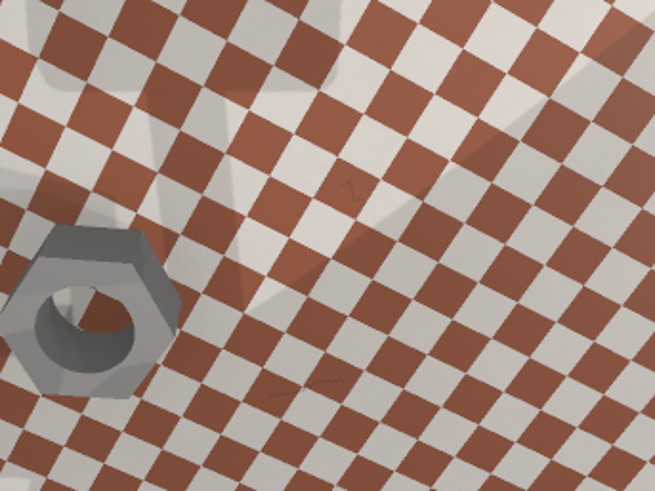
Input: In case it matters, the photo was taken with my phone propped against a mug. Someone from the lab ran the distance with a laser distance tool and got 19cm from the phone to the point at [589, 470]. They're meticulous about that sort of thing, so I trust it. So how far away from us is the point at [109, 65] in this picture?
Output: It's 15.2cm away.
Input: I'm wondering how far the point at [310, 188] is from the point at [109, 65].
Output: 3.8cm
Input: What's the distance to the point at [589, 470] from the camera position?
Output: You said it's 19cm.
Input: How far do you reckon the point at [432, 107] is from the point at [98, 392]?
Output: I get 7.3cm.
